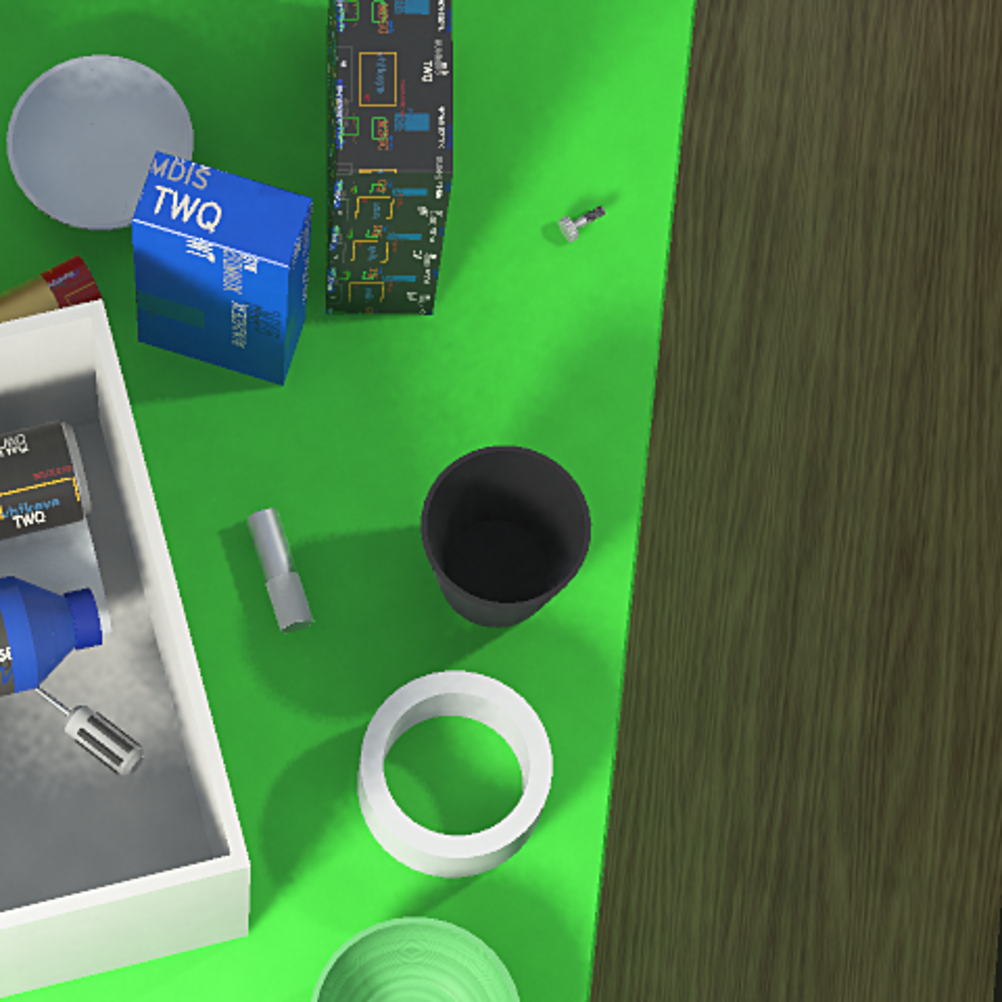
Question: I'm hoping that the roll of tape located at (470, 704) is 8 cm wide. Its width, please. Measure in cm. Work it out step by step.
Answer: Depth: about 218.1 cm
Edge pixels: (364, 744), (544, 804)
Apparent size = sqrt((544 - 364)^2 + (804 - 744)^2) = 190 px
Focal length: about 4230 px
Actual size = depth * apparent size / focal length = 218.1 * 190 / 4230 = 9.8 cm
